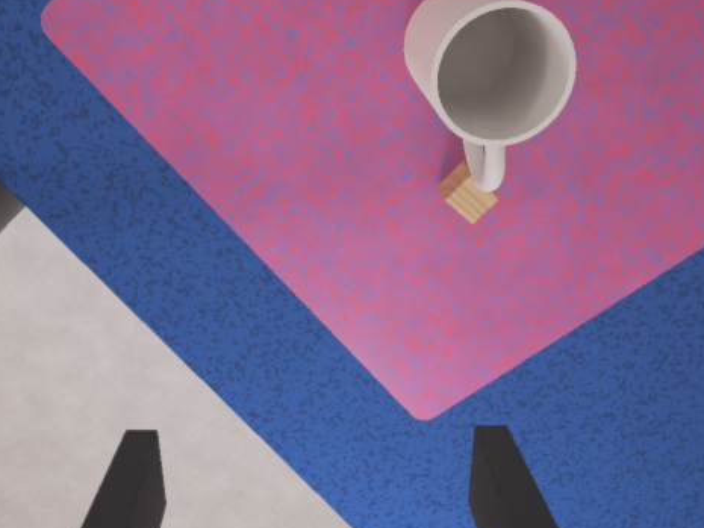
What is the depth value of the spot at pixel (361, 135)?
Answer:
It's roughly 16.8 inches from the lens.
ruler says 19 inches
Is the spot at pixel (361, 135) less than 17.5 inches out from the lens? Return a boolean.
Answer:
false
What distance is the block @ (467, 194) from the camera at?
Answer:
That's 18.8 inches.
